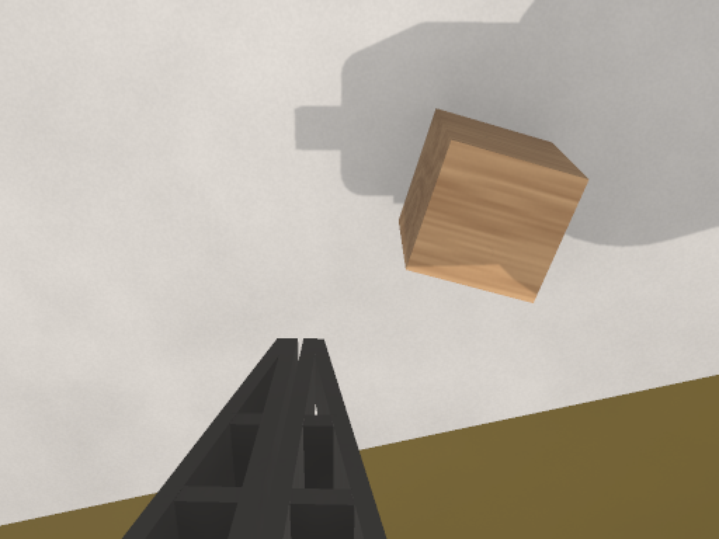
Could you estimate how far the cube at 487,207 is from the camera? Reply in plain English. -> Relative to the camera, the cube at 487,207 sits at a depth of 13 centimetres.
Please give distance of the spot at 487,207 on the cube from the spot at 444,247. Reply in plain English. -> Measured point to point, the spot at 487,207 on the cube and the spot at 444,247 are 1.2 centimetres apart.
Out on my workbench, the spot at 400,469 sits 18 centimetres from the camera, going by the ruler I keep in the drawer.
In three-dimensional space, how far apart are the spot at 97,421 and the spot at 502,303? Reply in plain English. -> Measured point to point, the spot at 97,421 and the spot at 502,303 are 10.5 centimetres apart.
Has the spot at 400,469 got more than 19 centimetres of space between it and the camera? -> no
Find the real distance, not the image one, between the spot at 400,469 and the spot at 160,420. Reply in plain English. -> Going straight from the spot at 400,469 to the spot at 160,420 covers 6.3 centimetres.
